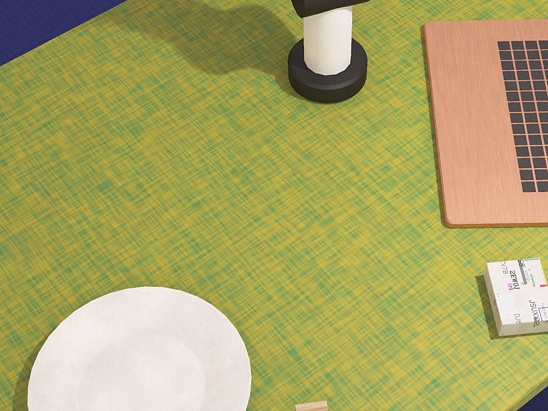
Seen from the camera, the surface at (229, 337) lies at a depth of 1193 millimeters.
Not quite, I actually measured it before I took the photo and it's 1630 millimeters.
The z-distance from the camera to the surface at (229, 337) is 1630 millimeters.
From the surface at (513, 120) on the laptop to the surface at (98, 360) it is 840 millimeters.
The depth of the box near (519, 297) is 1640 millimeters.
